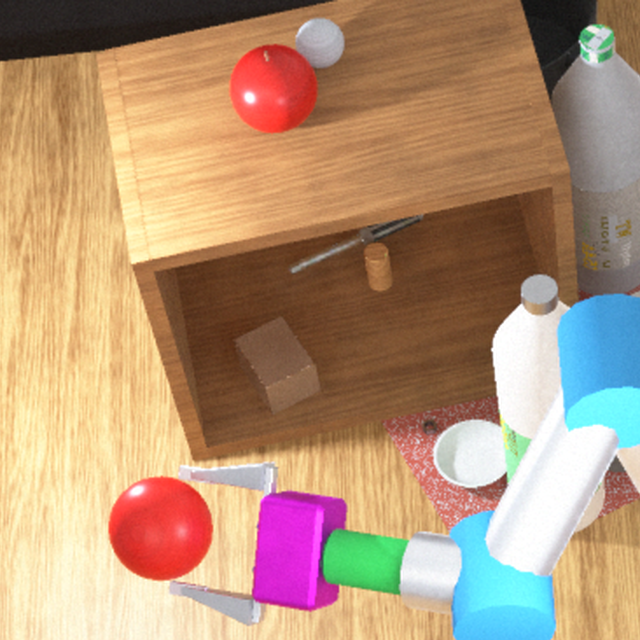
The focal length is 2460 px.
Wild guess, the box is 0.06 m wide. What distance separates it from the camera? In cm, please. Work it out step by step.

Physical span ≈ 6.0 cm
Edges: (250, 379), (305, 349)
Apparent span = √((305 - 250)² + (379 - 349)²) = 63 px
Depth = focal length · physical span / apparent span = 2460 · 6.0 / 63 = 234.3 cm
